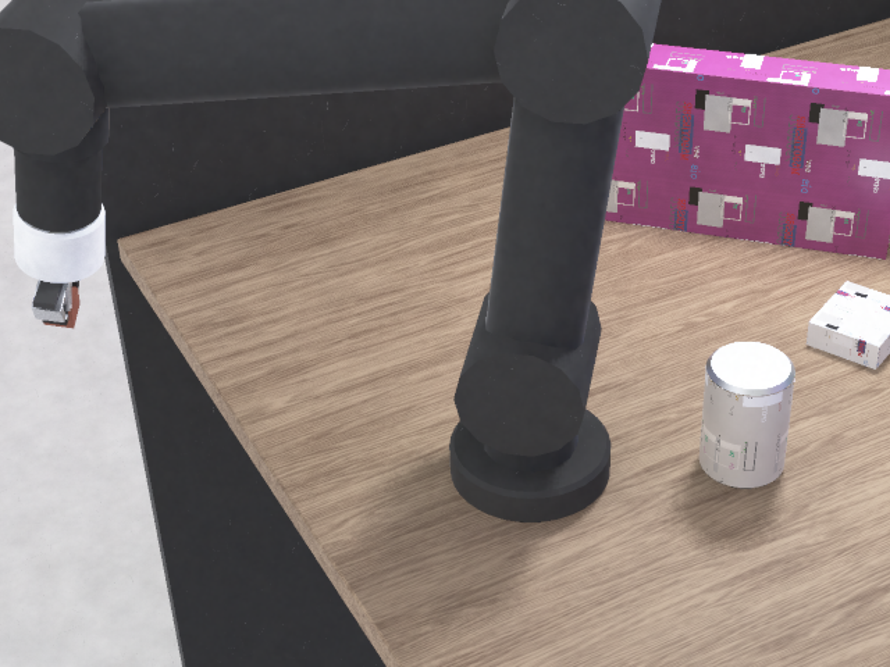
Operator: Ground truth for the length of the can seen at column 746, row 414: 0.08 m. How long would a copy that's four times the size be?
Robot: Going by the figure you gave, it's 0.32 m.
